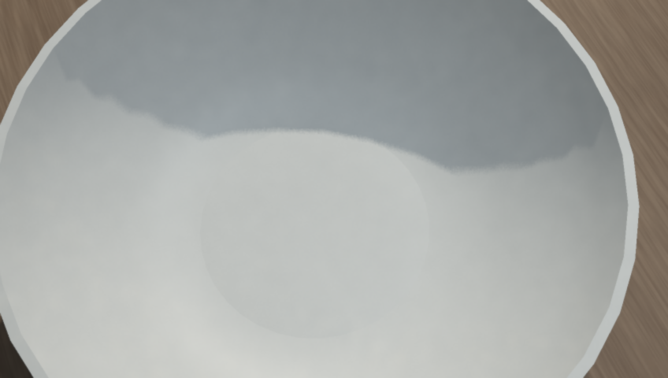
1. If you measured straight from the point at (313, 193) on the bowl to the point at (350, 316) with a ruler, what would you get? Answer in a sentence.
Between the point at (313, 193) on the bowl and the point at (350, 316), the distance is 4.4 cm.
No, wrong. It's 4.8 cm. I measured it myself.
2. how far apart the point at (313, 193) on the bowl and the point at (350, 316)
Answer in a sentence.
The Euclidean distance from the point at (313, 193) on the bowl to the point at (350, 316) measures 4.8 cm.
